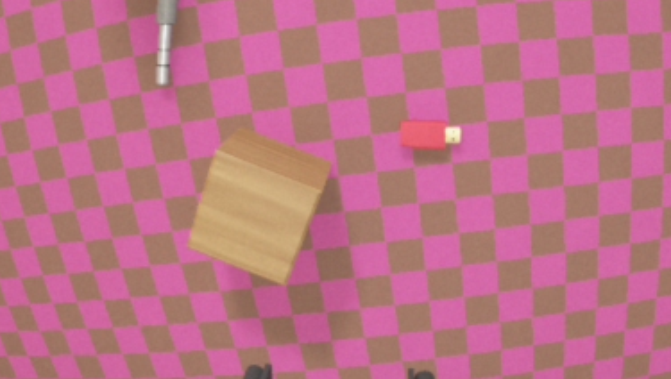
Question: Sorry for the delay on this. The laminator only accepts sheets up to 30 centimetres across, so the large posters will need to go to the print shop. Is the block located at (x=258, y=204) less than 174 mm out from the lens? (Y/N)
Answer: N.

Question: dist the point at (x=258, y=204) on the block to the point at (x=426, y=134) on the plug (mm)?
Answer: 85 mm.

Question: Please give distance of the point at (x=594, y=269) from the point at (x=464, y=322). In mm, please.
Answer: 77 mm.

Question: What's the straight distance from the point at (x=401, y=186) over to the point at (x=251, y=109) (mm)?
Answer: 82 mm.

